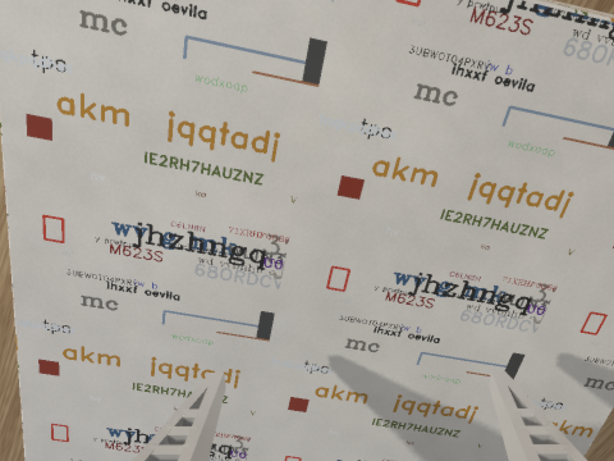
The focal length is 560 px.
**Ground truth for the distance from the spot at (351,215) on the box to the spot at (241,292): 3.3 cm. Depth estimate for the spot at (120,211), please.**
12.5 cm.

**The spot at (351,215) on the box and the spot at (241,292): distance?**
3.3 cm.

